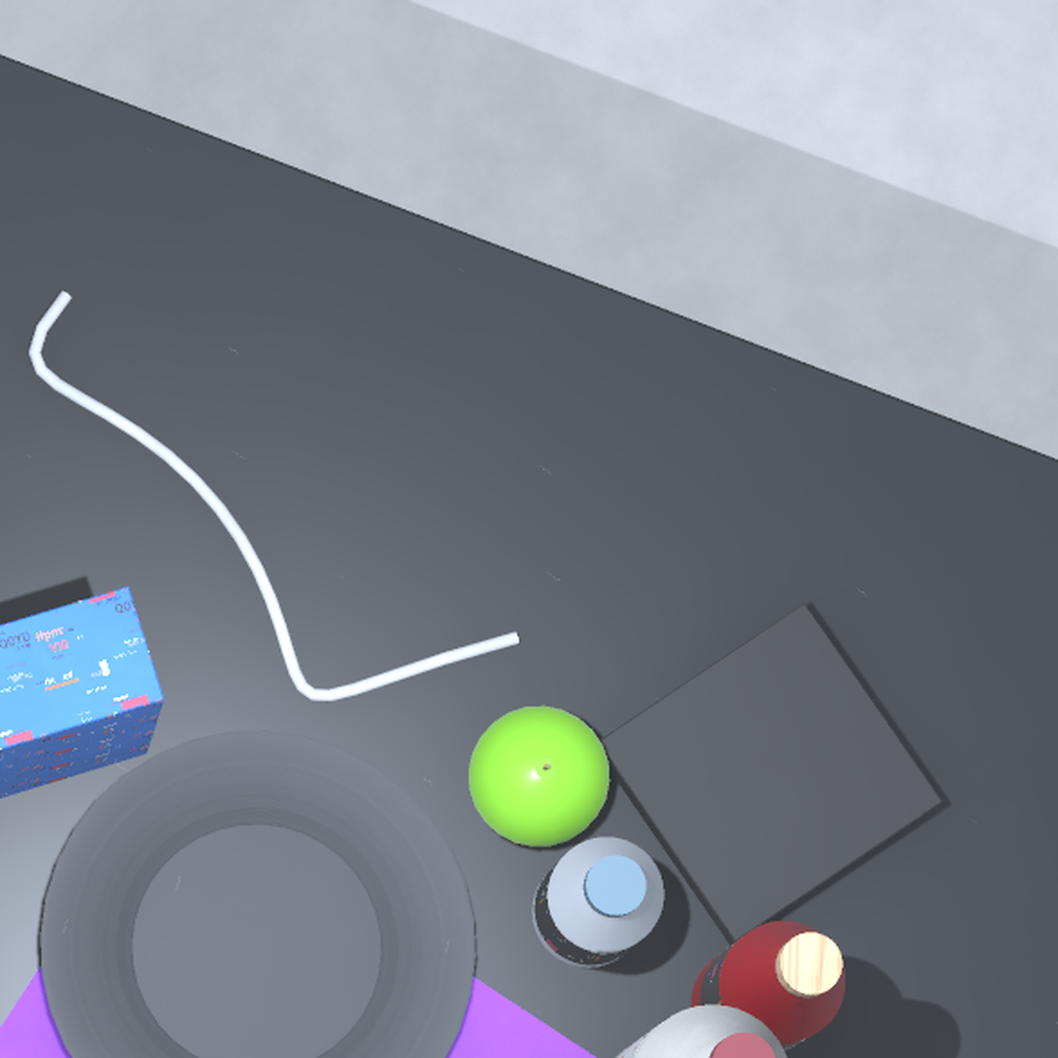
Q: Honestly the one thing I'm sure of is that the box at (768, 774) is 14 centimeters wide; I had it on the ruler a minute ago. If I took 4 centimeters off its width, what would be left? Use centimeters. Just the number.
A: 10
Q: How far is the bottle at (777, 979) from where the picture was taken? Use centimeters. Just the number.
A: 341
